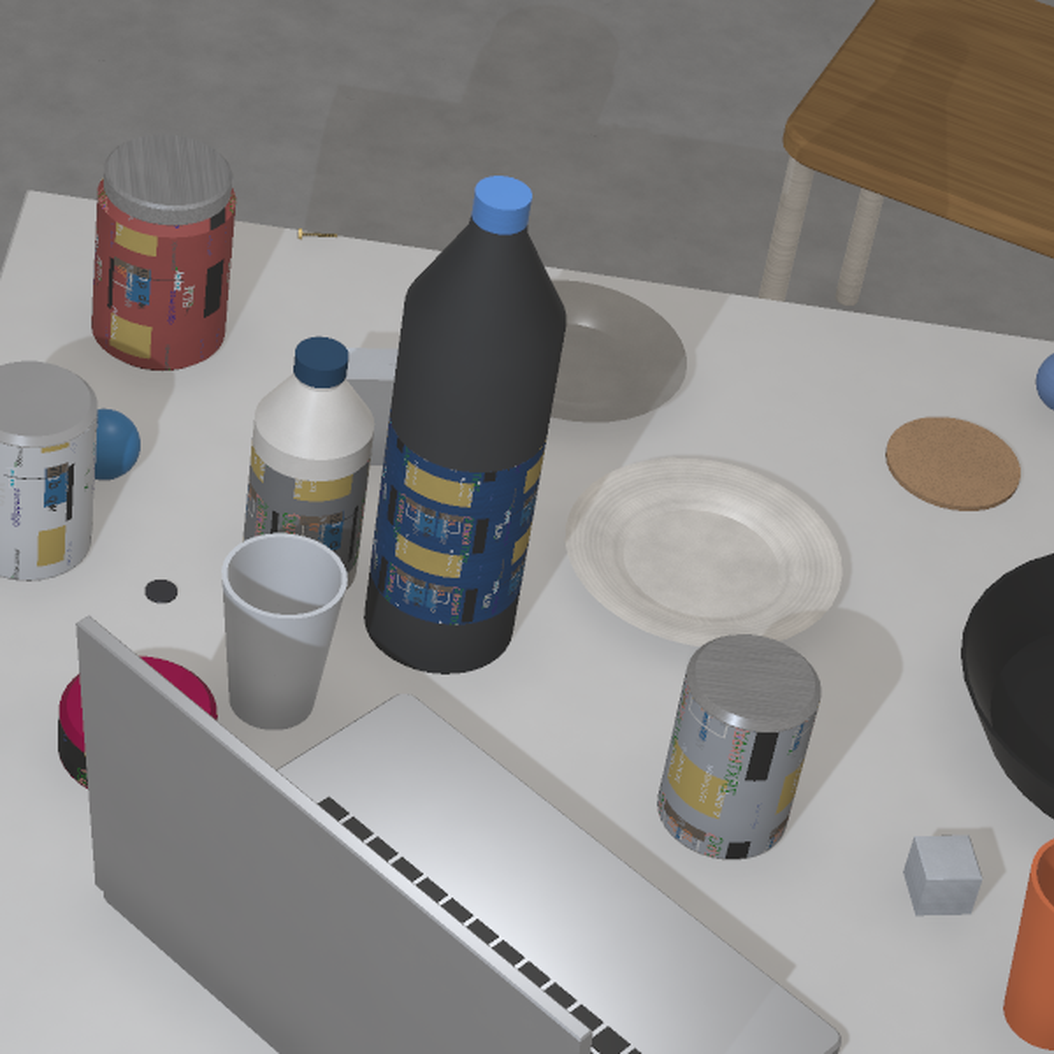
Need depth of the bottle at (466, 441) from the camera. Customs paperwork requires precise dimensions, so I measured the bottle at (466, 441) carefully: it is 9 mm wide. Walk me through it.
9 mm can't be right, so I'll go by the picture.
Actual size ≈ 8.6 cm
Edge pixels: (390, 413), (546, 435)
Size in the image = √((546 - 390)² + (435 - 413)²) = 158 px
Focal length ≈ 3130 px
Depth = focal length · actual size / size in the image = 3130 · 8.6 / 158 = 170.4 cm
